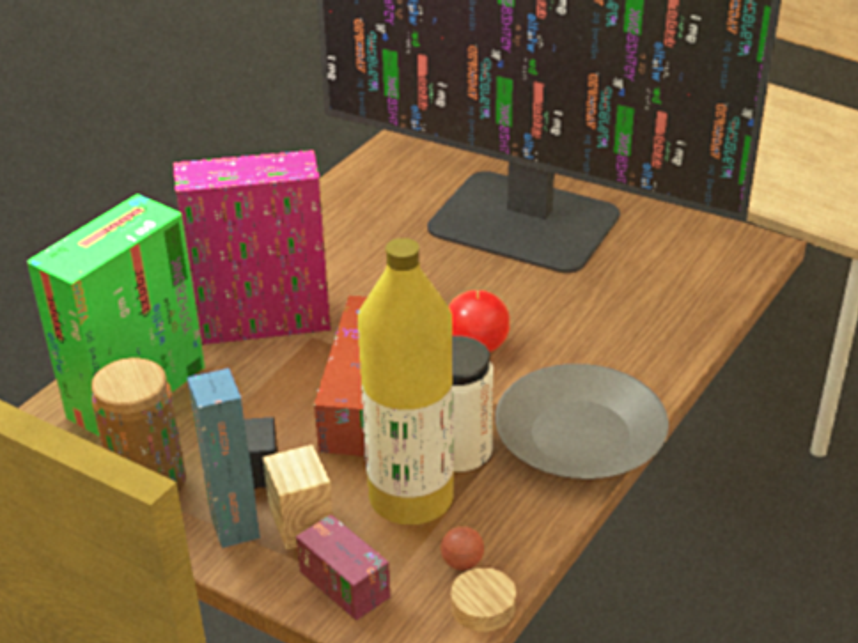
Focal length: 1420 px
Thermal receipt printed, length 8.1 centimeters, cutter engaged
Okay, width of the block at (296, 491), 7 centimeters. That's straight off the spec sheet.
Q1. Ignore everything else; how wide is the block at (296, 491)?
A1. 7 centimeters

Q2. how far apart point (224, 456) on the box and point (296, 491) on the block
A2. ~9 centimeters

